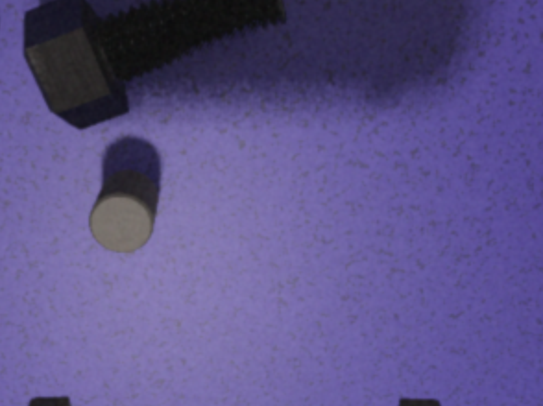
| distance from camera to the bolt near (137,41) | 6.8 inches |
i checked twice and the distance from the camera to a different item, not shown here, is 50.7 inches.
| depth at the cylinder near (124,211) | 7.3 inches |
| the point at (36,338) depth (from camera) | 8.9 inches |
